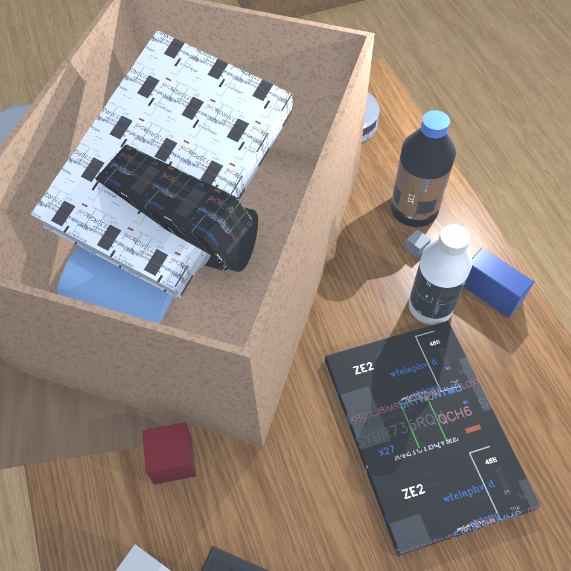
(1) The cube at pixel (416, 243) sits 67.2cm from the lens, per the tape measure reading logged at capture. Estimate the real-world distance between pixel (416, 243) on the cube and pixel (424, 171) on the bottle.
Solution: around 7.8cm
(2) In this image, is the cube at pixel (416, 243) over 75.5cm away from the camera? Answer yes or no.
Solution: no
